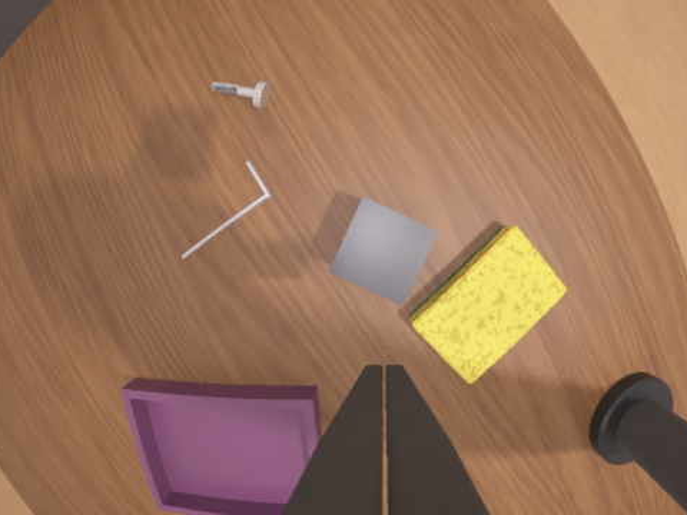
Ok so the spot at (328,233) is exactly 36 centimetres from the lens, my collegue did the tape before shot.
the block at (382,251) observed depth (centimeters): 29
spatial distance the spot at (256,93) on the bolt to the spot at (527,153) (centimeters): 26
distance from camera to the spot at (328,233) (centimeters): 36
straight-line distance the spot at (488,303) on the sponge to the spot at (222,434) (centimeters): 31
